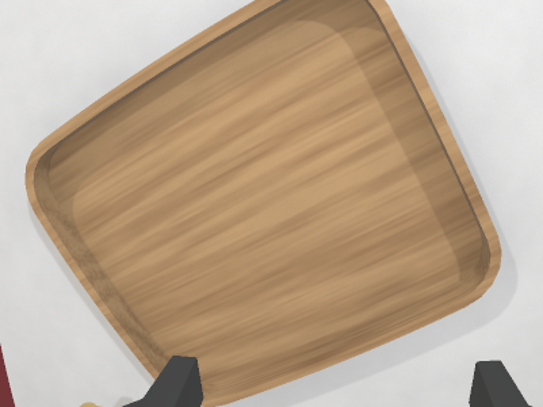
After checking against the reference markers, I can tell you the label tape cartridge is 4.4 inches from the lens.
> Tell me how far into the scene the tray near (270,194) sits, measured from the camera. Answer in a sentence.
It's roughly 9.9 inches from the lens.
